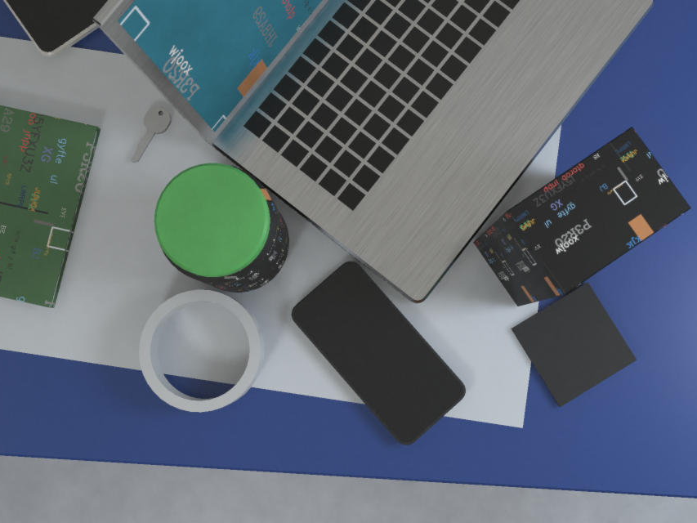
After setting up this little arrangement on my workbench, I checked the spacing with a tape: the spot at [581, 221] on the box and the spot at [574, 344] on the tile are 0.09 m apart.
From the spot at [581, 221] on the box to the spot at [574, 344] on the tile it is 0.09 m.
